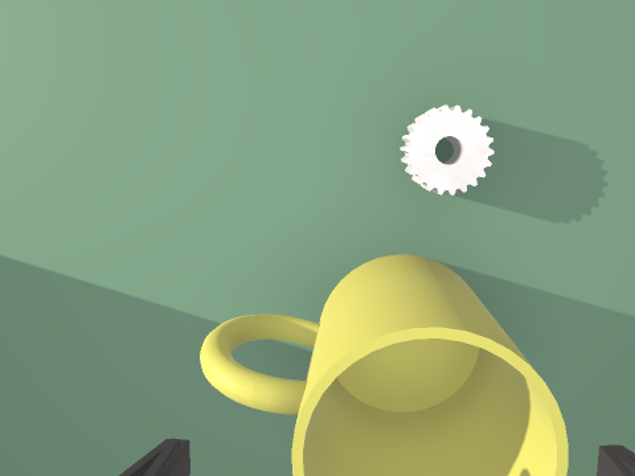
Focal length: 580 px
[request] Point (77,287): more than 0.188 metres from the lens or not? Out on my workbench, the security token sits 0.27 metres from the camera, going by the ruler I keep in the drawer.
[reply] yep
